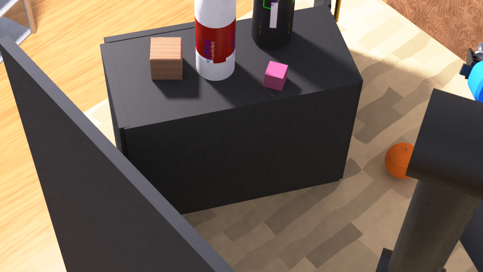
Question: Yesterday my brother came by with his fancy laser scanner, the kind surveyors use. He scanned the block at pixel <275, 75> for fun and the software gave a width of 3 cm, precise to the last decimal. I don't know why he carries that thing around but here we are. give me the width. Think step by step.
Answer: Actual size = 3.0 cm (as stated)
So the width is 3.0 cm.
